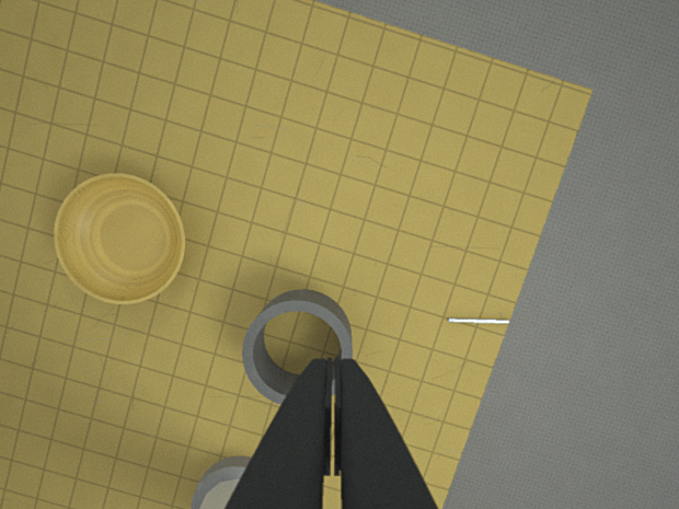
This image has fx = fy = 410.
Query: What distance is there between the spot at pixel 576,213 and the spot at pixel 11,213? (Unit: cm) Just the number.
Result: 111.4
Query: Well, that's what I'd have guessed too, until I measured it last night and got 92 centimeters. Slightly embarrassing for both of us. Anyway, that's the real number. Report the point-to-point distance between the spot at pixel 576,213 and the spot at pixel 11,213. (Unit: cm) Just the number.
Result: 92
